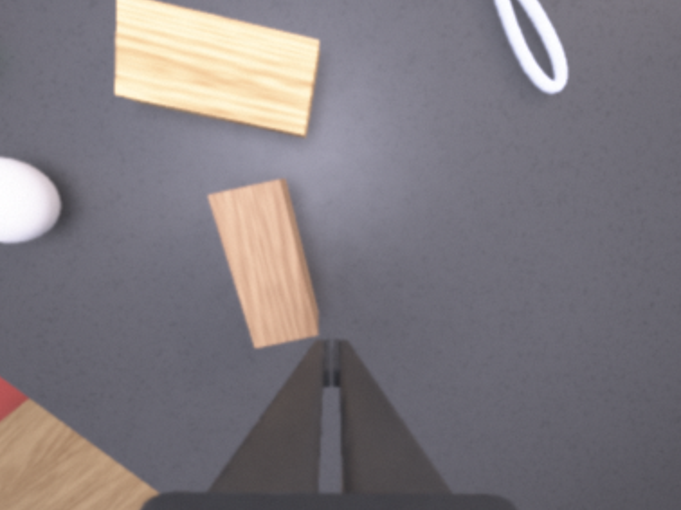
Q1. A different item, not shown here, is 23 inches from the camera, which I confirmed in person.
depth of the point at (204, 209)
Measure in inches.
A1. 8.1 inches

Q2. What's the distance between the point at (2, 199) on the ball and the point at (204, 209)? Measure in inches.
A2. 3.5 inches

